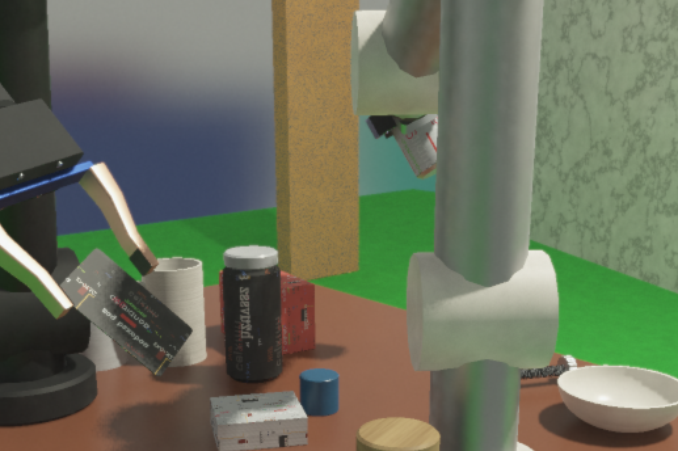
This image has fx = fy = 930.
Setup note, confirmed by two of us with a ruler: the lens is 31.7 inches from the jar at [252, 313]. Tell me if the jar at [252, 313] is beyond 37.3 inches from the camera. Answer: nope
